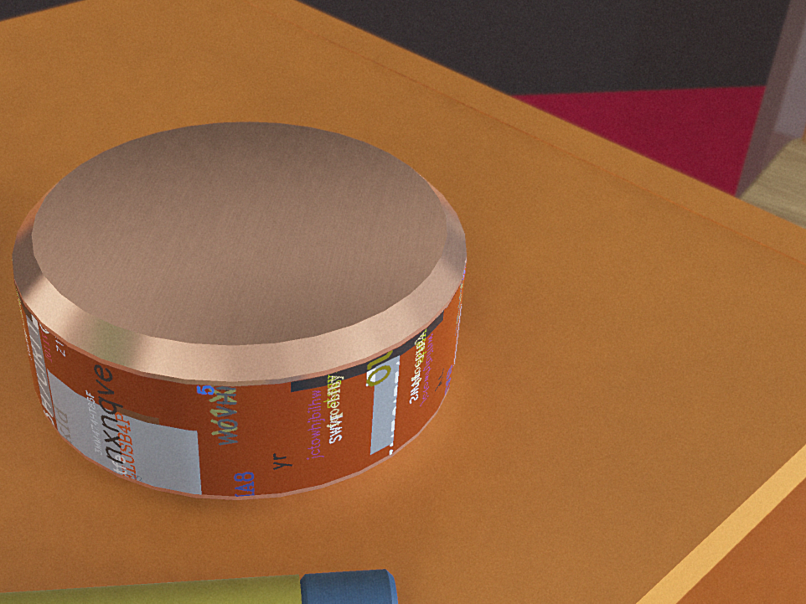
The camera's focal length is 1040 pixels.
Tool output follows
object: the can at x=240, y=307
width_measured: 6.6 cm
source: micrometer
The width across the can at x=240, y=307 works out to 6.6 cm.
